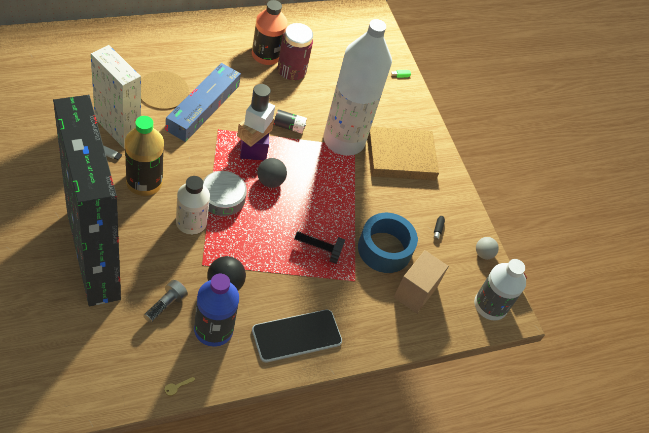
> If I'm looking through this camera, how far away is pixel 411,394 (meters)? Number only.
2.43
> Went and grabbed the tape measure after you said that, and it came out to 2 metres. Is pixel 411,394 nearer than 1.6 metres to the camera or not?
No.
